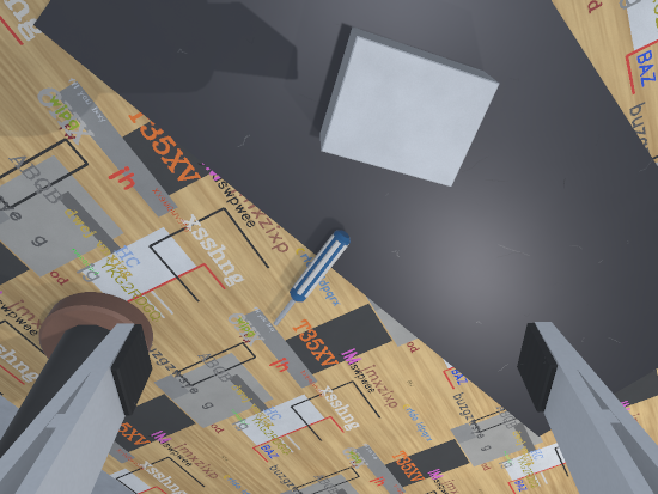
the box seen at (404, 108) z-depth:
32.5 centimetres
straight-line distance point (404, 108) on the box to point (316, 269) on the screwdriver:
15.3 centimetres
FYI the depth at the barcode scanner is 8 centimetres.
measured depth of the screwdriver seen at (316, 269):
41.3 centimetres
